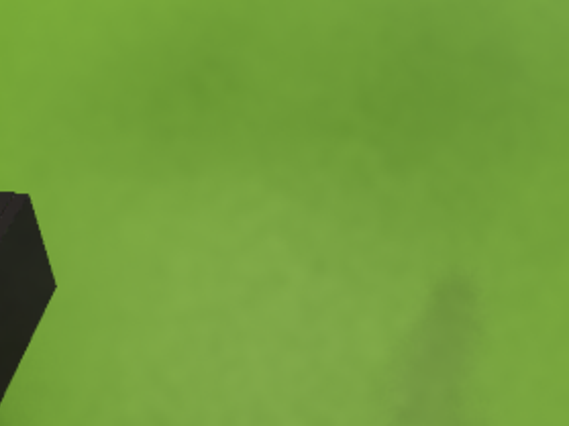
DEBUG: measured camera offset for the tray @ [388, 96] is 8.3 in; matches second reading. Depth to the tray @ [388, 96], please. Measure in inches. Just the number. 8.3
